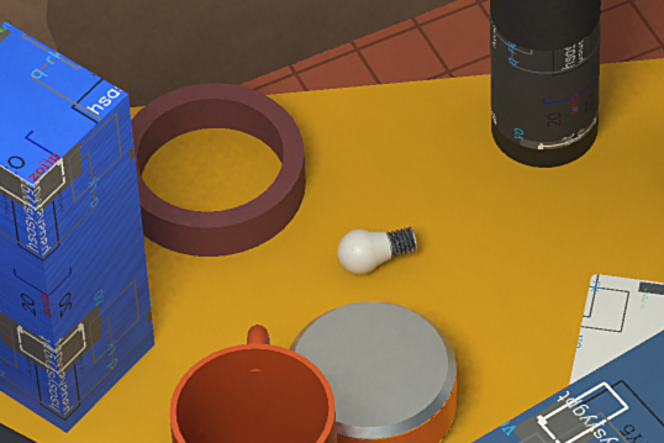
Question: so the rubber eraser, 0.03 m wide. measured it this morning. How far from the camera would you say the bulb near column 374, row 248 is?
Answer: 2.25 m

